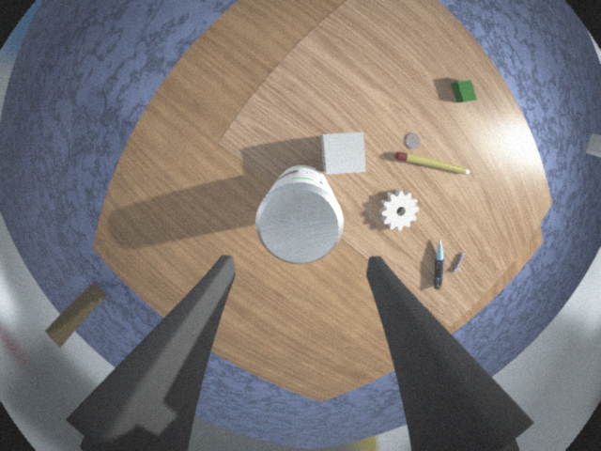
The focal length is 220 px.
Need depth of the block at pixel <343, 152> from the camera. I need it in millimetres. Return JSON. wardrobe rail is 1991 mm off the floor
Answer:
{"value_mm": 210}
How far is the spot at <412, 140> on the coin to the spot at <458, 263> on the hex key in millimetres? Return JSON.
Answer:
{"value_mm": 225}
